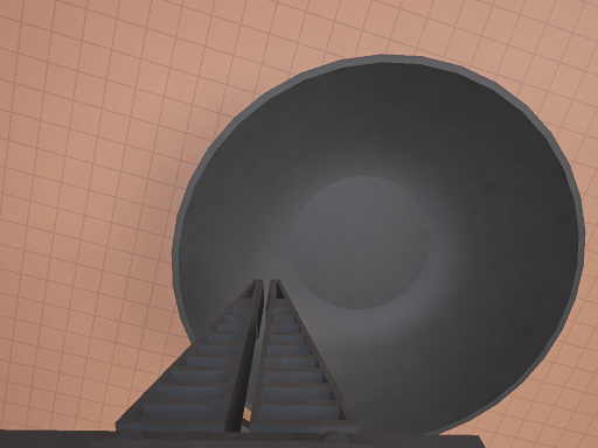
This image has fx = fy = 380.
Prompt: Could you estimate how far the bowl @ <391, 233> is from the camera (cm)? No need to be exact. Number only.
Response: 22

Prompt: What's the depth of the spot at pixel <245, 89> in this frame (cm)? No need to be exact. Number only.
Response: 20

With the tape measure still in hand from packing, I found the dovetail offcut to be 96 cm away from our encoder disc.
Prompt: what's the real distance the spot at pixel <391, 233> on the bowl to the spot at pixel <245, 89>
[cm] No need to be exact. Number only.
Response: 11

